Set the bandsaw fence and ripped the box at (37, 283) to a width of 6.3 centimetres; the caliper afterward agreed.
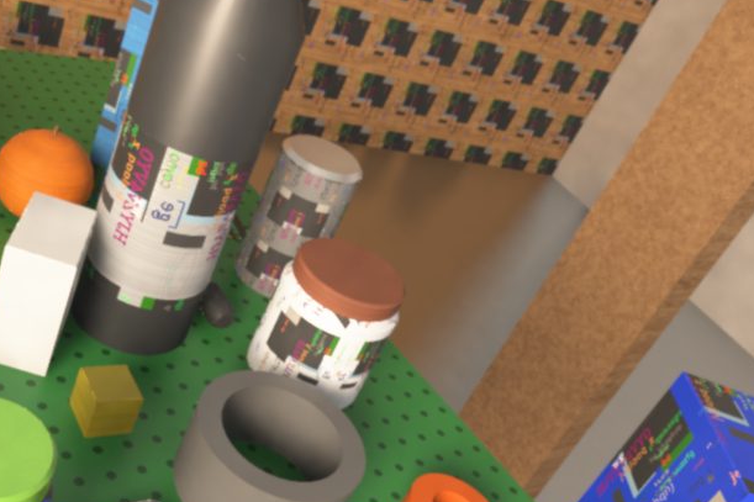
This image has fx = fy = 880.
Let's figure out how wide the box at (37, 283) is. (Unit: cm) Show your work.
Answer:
True size ≈ 6.3 cm (as stated)
No estimate is needed, so the answer is 6.3 cm.
